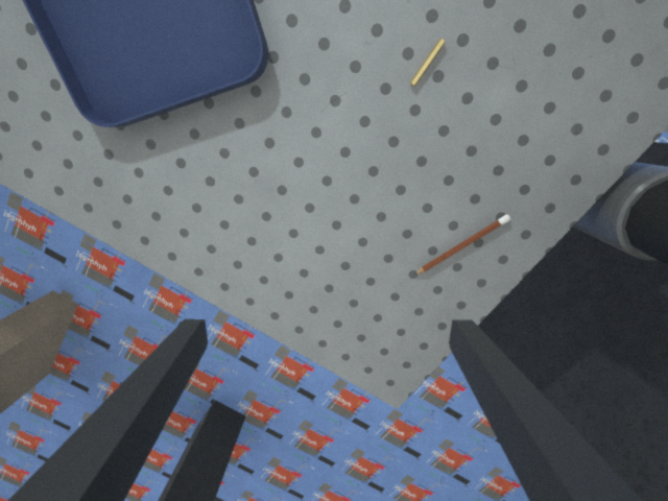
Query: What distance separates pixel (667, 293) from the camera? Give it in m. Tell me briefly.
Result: Estimated at 0.527 m.
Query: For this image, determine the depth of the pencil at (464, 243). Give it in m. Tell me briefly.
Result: About 0.364 m.
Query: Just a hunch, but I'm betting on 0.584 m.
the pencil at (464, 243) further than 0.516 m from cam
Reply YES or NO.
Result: NO.
